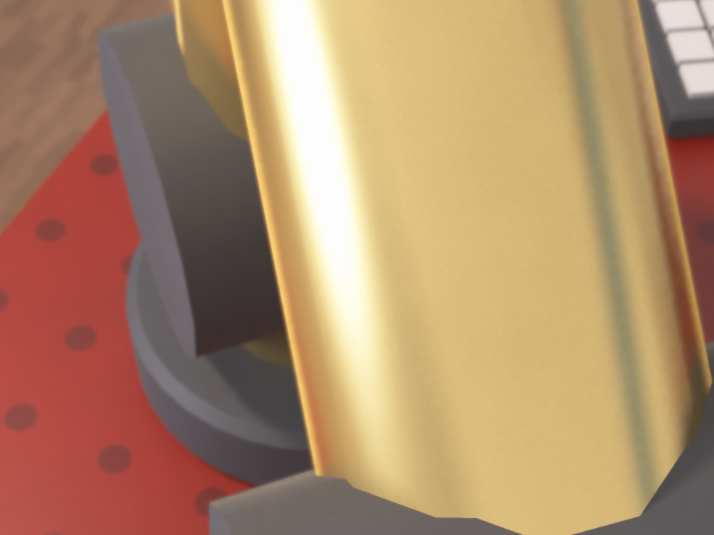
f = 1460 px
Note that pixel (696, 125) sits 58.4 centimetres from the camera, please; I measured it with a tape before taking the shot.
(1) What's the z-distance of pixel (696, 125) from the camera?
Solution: 58.4 centimetres
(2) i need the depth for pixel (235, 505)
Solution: ~26.6 centimetres
